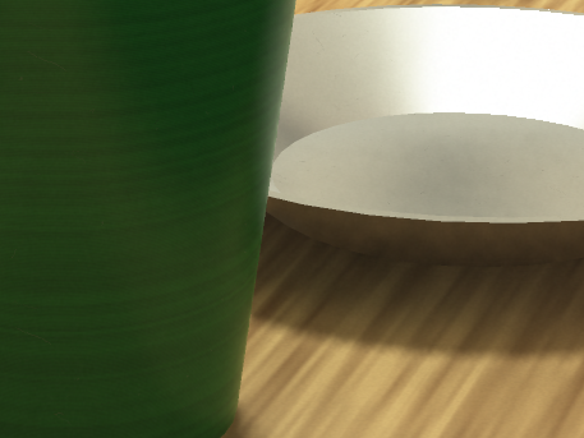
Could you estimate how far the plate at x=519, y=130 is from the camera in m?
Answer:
0.531 meters
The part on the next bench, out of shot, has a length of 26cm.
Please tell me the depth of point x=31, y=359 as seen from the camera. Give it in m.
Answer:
0.35 meters
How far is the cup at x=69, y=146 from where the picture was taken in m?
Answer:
0.33 meters
